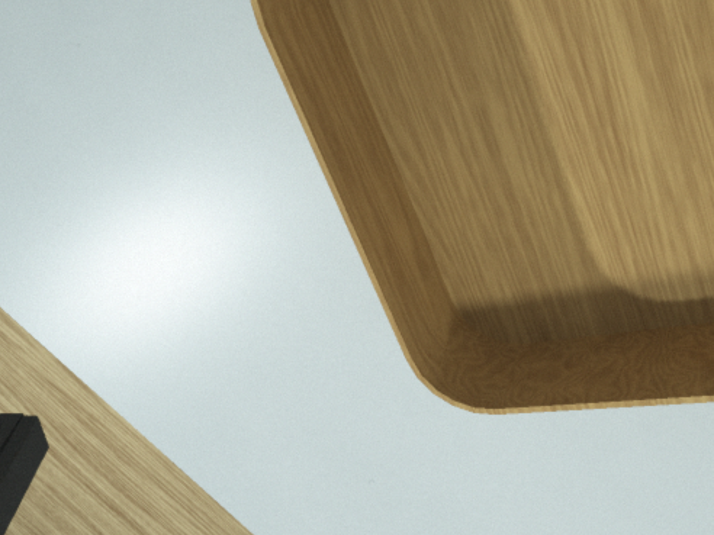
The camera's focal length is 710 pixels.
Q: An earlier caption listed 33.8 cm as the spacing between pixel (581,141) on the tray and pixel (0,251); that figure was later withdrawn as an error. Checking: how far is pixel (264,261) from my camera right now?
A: 33.7 cm
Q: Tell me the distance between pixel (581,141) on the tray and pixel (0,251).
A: 34.6 cm
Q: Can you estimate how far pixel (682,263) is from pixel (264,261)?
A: 18.2 cm
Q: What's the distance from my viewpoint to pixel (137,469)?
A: 193.9 cm
